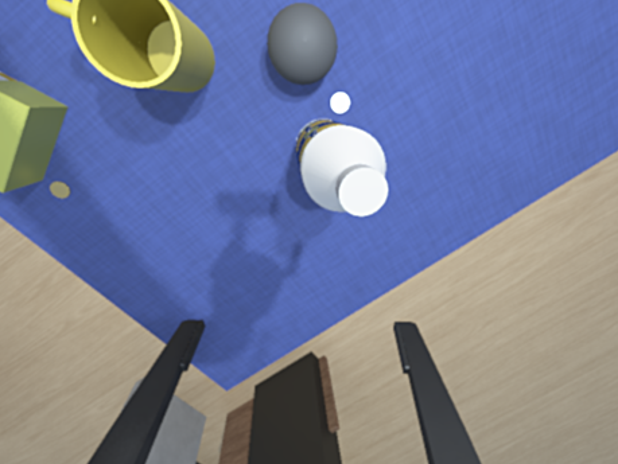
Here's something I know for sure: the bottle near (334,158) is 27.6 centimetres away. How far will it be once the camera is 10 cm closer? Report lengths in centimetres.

17.6

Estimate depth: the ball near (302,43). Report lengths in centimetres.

34.3

